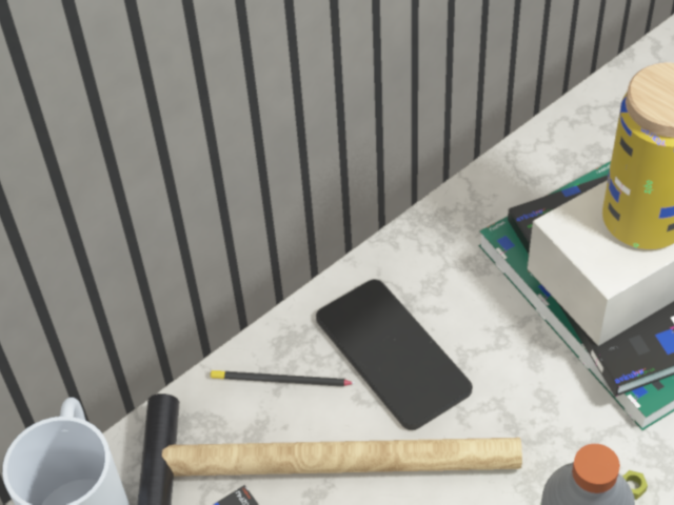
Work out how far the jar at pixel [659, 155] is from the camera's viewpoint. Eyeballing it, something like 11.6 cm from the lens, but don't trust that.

98.9 cm

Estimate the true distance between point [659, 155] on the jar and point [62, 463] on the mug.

51.6 cm

